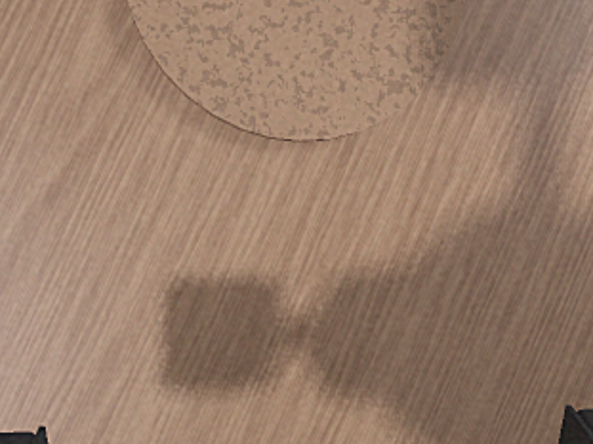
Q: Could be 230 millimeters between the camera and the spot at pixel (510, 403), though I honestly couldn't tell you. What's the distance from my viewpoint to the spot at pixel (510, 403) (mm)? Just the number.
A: 197
